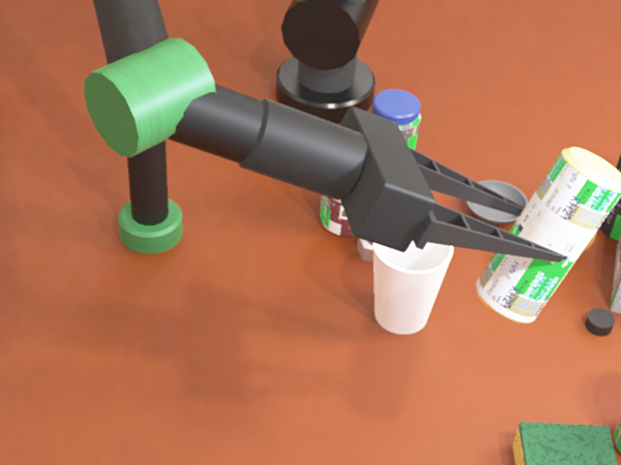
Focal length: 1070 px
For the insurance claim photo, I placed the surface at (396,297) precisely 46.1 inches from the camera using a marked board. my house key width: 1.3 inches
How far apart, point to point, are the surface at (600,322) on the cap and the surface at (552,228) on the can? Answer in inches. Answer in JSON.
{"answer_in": 19.4}
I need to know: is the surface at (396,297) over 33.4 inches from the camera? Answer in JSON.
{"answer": true}
